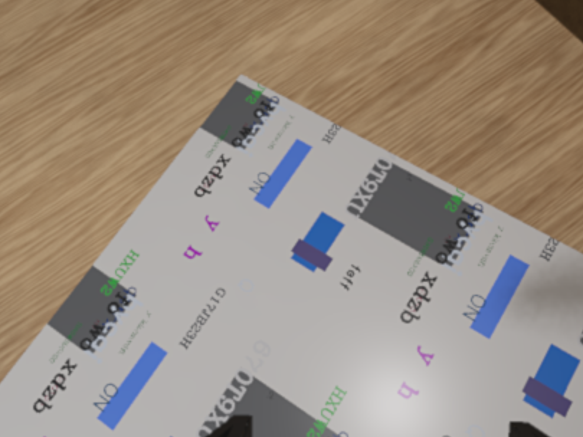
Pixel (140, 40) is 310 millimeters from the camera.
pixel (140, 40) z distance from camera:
310 millimeters
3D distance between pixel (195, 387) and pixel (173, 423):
17 millimeters
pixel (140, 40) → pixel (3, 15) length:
89 millimeters
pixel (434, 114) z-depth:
262 millimeters
